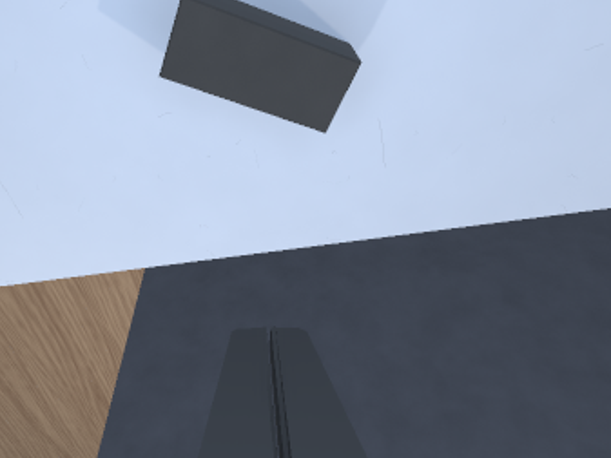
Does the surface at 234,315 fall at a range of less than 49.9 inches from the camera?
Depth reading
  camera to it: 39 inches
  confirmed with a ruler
Yes.
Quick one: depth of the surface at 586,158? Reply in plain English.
The distance between the lens and the surface at 586,158 is 17.6 inches.
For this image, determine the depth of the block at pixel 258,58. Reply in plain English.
The distance between the lens and the block at pixel 258,58 is 12.2 inches.
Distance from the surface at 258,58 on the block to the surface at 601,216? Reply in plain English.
Going straight from the surface at 258,58 on the block to the surface at 601,216 covers 42.2 inches.
